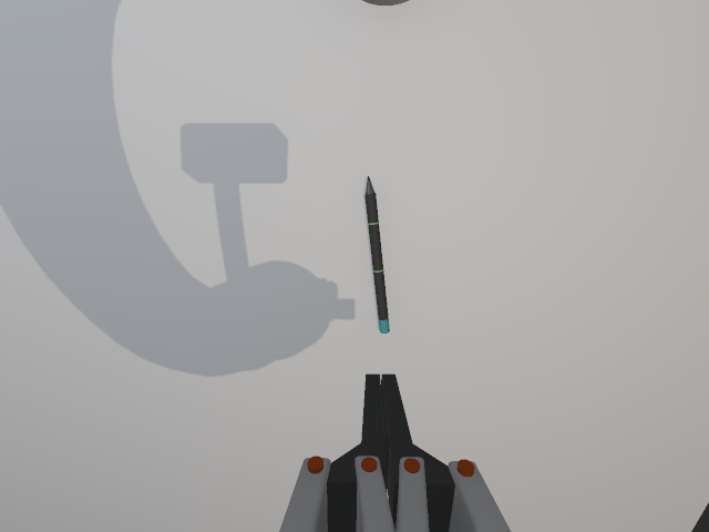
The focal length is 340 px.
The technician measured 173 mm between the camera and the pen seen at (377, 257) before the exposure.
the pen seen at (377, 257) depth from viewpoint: 173 mm
